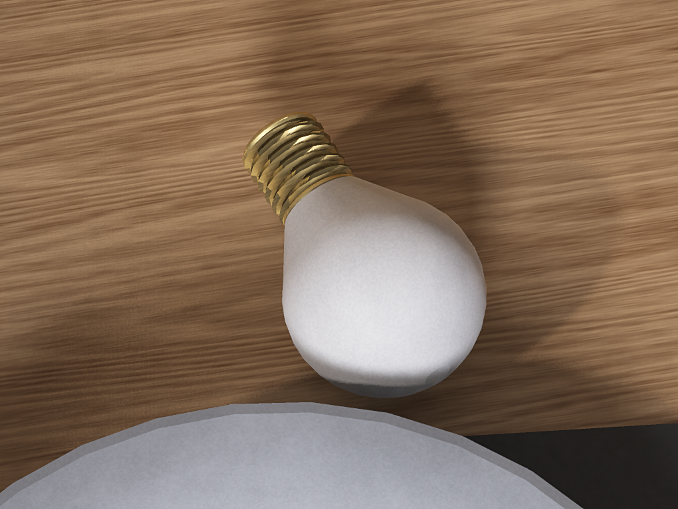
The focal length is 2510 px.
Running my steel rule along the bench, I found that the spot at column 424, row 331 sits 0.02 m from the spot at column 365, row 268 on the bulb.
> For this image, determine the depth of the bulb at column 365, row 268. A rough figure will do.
0.58 m
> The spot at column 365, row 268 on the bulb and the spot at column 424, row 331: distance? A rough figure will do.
0.02 m
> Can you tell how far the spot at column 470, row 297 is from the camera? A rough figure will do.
0.59 m
